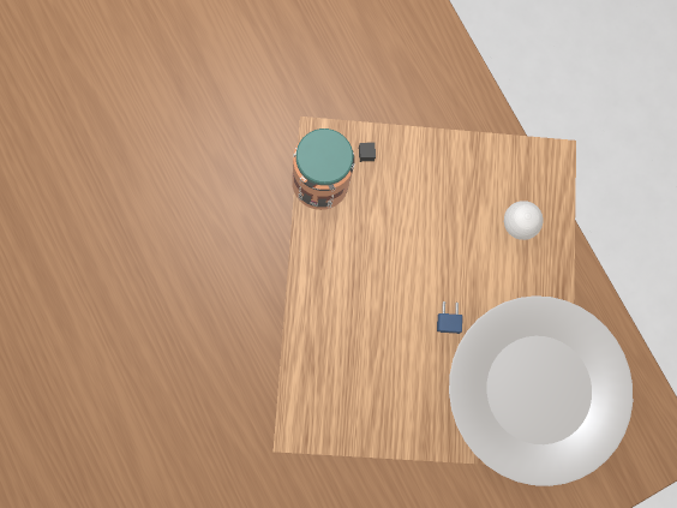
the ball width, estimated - 0.05 meters
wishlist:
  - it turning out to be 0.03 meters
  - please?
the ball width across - 0.05 meters
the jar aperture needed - 0.08 meters
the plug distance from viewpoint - 1.45 meters
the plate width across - 0.26 meters
